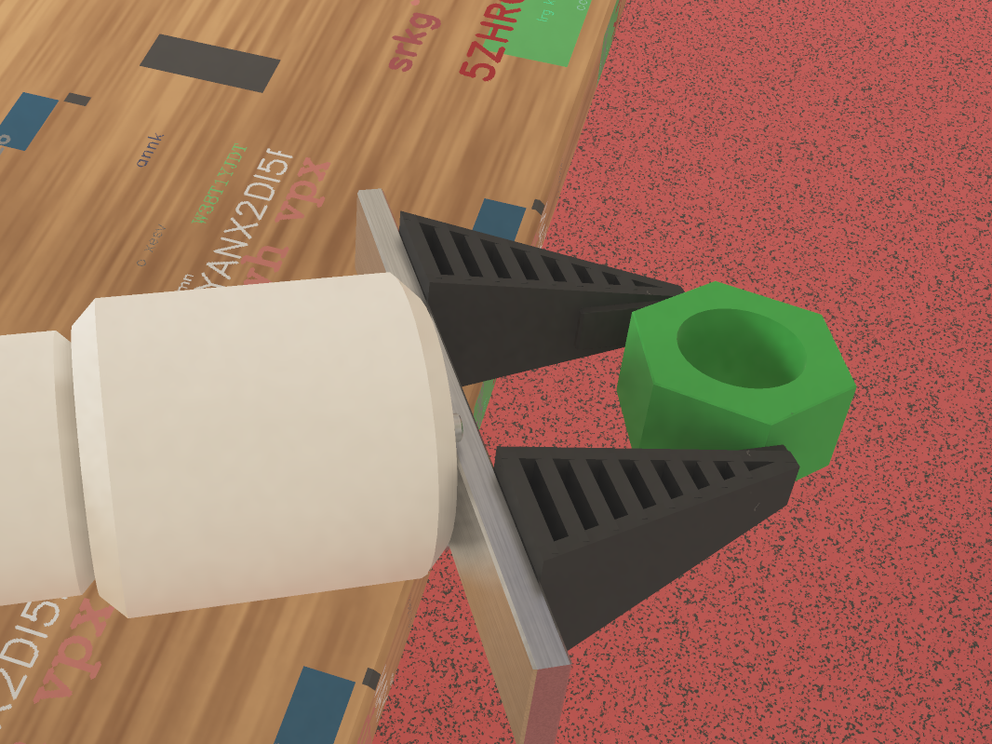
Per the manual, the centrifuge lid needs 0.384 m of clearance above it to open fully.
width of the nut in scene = 0.043 m
